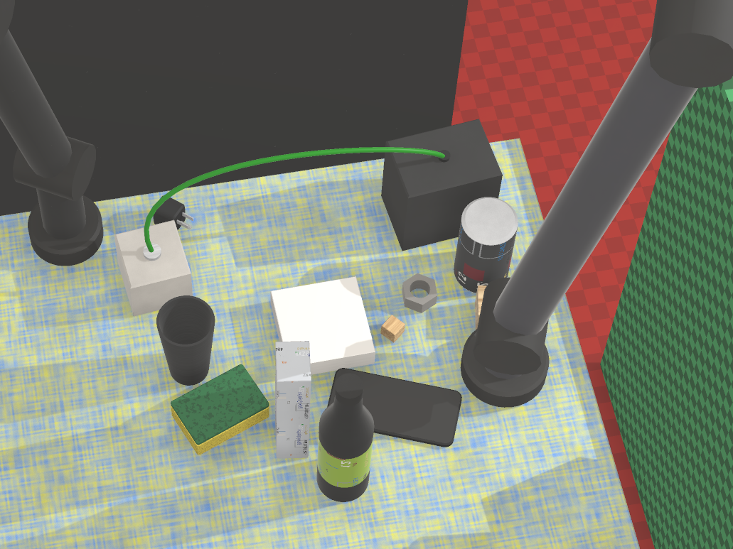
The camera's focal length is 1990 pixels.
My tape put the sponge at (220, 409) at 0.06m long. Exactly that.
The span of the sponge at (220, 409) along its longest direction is 0.06m.
